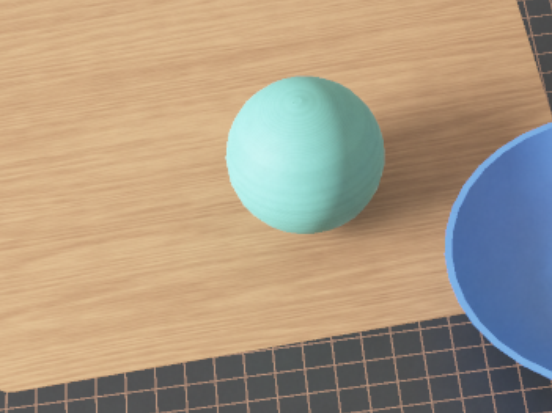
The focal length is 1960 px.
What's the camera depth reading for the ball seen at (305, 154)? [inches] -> approximately 32 in
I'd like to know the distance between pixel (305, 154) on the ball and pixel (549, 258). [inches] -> approximately 4.6 in
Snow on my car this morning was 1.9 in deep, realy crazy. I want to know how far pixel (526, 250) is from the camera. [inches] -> approximately 32.9 in
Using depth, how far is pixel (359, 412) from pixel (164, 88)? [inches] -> approximately 8.3 in
